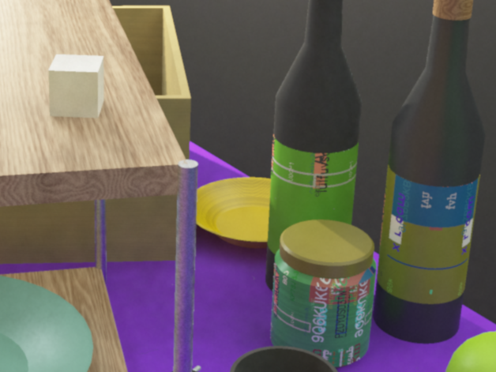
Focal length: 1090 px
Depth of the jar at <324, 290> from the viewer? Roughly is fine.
0.87 m
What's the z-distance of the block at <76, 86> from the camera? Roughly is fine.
0.62 m
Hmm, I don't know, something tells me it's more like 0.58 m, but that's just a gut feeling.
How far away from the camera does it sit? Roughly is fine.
0.62 m
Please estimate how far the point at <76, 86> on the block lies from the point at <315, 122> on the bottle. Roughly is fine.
0.36 m
